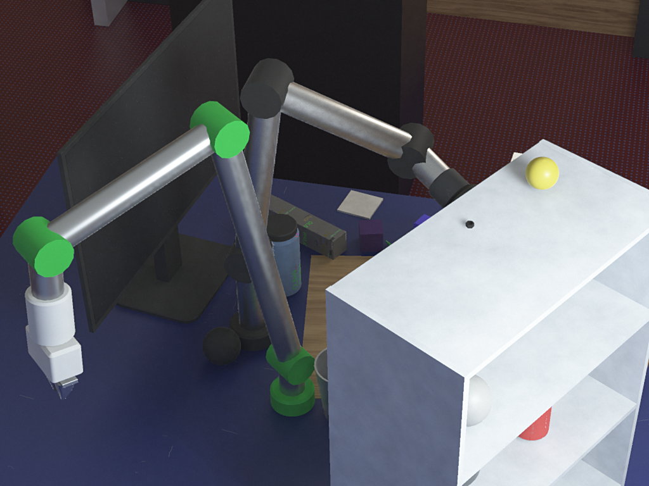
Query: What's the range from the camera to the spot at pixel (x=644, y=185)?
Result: 3.93 meters
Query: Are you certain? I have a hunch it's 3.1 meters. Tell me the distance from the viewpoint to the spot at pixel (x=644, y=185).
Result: 3.93 meters
